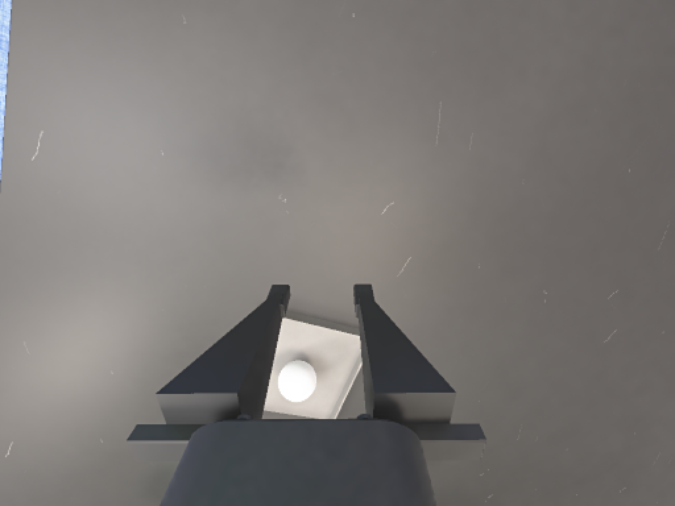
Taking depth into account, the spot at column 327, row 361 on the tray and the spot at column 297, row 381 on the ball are 5 centimetres apart.
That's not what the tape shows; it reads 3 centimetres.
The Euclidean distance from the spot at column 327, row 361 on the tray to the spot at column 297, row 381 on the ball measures 3 centimetres.
